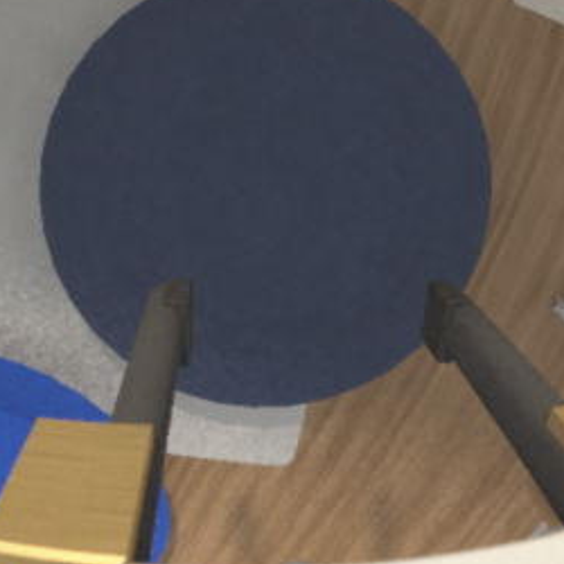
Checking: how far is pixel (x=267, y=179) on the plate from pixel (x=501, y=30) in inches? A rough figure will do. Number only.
6
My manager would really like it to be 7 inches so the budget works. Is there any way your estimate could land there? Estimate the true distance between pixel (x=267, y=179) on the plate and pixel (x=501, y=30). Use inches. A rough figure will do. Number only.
6
